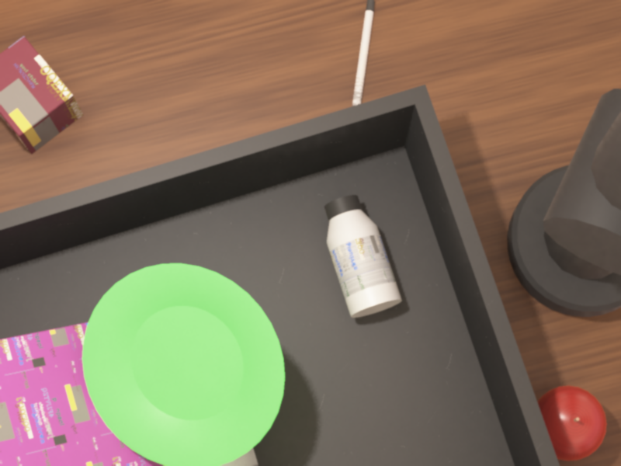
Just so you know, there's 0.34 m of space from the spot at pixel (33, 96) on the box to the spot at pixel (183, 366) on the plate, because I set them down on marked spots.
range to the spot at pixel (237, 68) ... 1.519 m
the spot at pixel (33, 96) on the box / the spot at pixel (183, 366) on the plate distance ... 0.34 m
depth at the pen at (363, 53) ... 1.515 m
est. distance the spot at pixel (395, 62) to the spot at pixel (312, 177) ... 0.163 m
